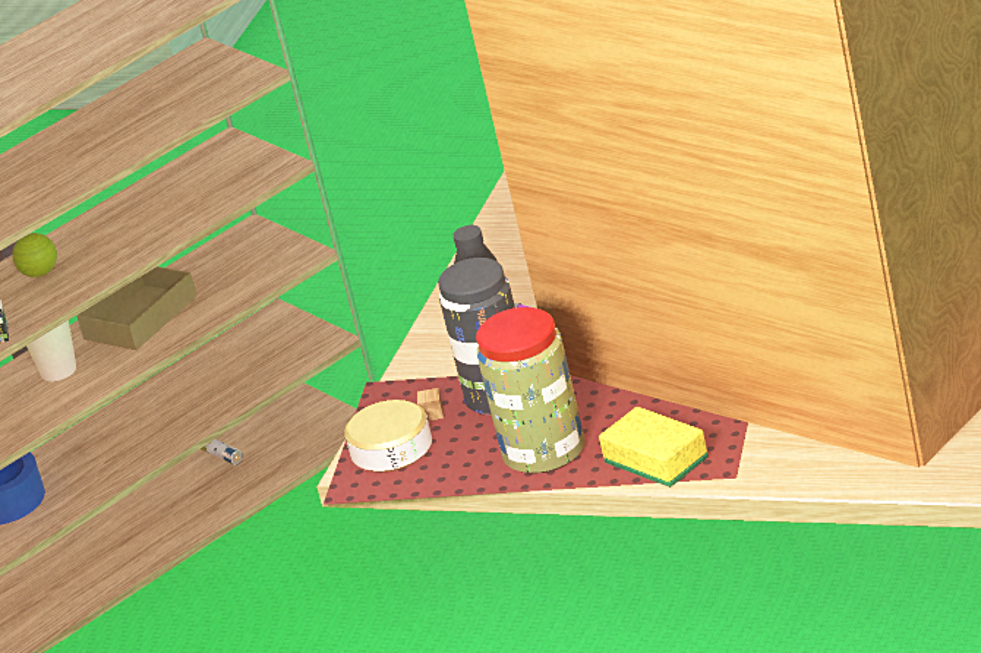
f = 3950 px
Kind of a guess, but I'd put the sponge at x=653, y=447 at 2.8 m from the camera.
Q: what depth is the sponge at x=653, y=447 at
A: 3.87 m
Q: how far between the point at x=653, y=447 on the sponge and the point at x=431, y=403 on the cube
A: 0.28 m
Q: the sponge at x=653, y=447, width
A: 0.06 m
